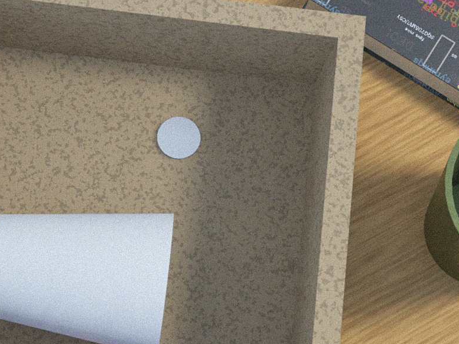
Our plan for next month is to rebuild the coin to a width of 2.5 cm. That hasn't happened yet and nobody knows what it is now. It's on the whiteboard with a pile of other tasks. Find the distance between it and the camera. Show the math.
True size ≈ 2.2 cm
Edge pixels: (163, 122), (193, 153)
Apparent size = √((193 − 163)² + (153 − 122)²) = 43 px
Focal length ≈ 1330 px
Distance = focal length × true size / apparent size = 1330 × 2.2 / 43 = 68.0 cm
